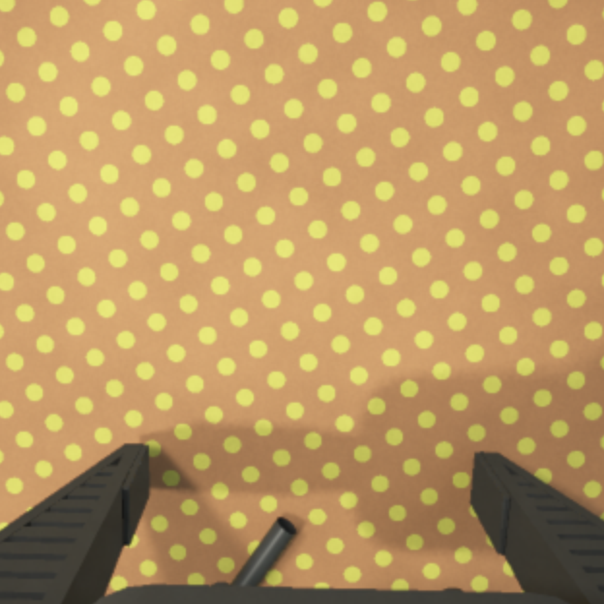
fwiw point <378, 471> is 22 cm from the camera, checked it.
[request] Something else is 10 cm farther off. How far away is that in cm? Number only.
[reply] 32
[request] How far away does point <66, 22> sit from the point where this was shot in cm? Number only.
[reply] 19.1
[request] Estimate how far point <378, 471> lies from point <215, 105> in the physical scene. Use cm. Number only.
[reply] 13.7
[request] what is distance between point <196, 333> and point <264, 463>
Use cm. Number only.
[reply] 5.2
